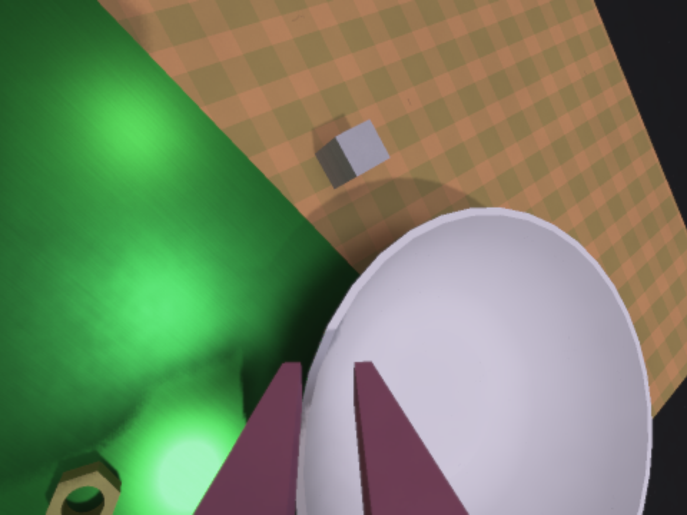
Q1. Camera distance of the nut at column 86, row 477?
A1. 142 millimeters.

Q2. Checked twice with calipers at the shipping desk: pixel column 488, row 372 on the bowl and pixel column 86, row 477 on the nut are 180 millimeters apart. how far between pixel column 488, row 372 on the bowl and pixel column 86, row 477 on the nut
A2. 180 millimeters.

